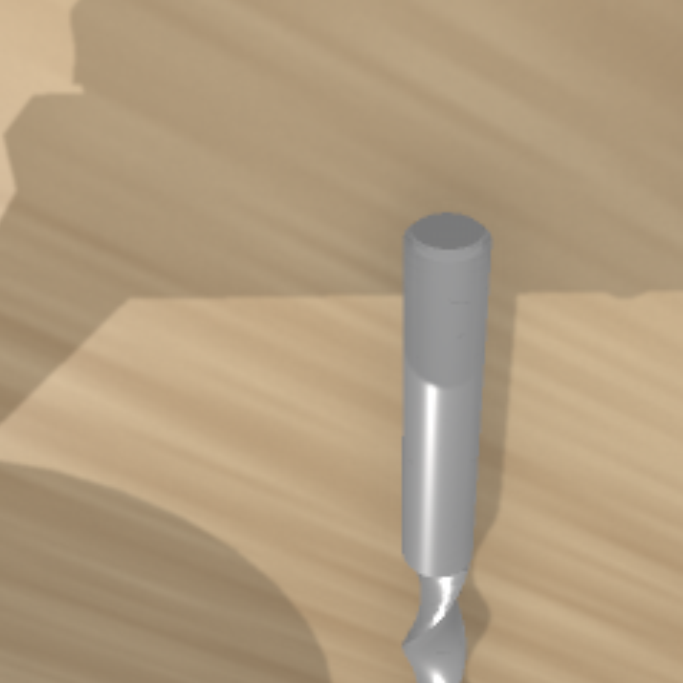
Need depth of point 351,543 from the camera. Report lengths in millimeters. 114
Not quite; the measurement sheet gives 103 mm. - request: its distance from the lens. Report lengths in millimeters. 103
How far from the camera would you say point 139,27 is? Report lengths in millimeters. 70
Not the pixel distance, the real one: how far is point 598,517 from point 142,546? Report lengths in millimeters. 46
